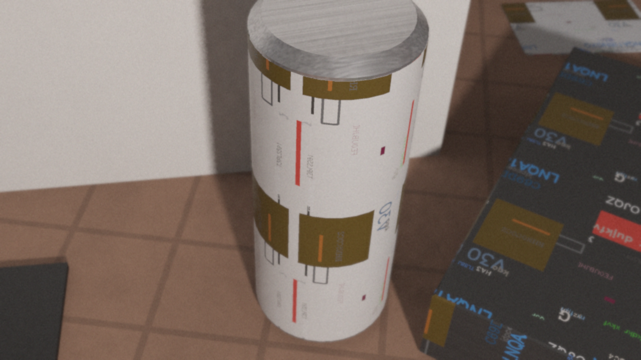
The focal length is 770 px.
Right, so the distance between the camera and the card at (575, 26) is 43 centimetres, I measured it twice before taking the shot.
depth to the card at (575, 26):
43 centimetres
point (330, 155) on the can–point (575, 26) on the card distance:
27 centimetres
